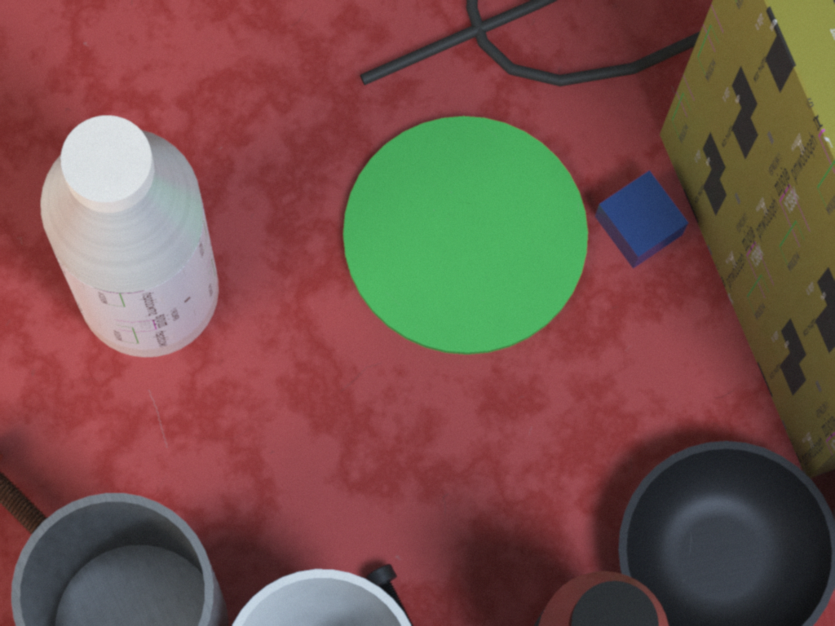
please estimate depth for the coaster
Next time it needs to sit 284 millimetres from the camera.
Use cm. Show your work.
Actual size ~ 9.8 cm
Edges: (347, 206), (583, 264)
Apparent size = sqrt((583 - 347)**2 + (264 - 206)**2) = 243 px
Focal length ~ 2550 px
Depth = focal length * actual size / apparent size = 2550 * 9.8 / 243 = 102.8 cm
